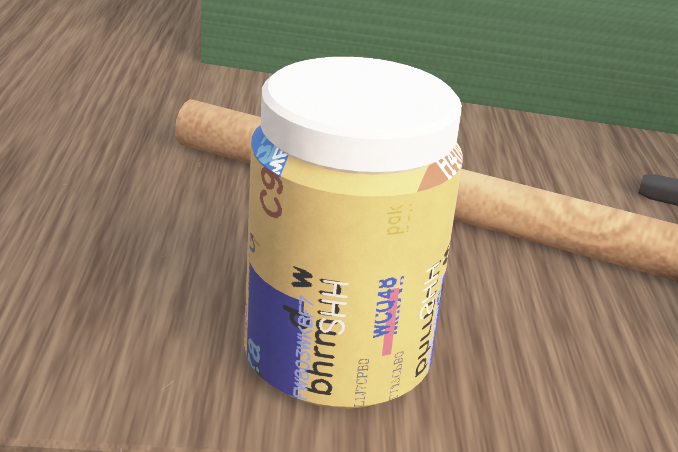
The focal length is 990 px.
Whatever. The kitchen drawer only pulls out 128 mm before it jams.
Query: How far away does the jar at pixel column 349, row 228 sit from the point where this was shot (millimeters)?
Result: 308 mm
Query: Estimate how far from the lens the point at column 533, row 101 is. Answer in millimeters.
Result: 598 mm
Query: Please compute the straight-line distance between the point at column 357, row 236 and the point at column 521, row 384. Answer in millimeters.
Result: 105 mm
